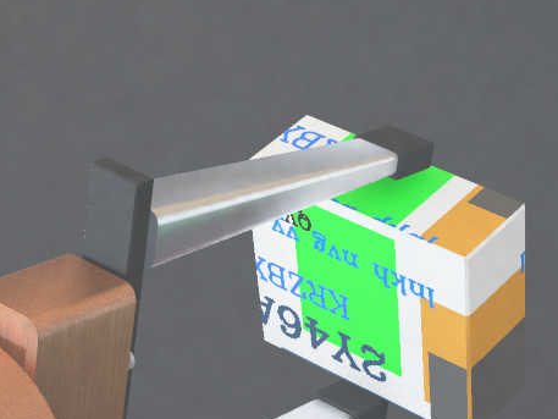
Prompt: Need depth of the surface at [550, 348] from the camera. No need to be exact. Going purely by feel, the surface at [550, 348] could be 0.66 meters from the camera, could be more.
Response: 1.69 meters

